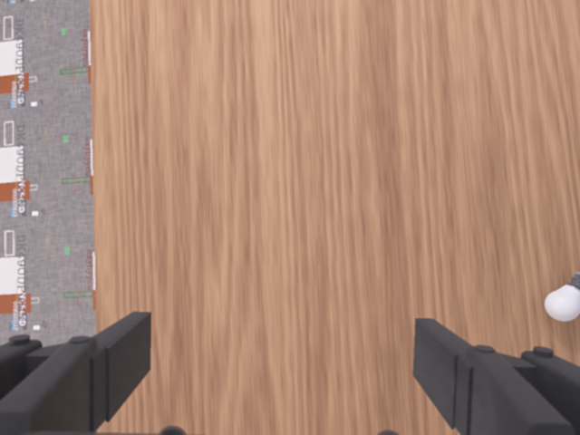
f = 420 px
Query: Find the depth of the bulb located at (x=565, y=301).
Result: 405 mm
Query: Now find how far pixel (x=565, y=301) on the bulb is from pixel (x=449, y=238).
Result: 120 mm
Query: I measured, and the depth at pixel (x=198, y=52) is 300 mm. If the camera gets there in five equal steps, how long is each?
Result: 60 mm
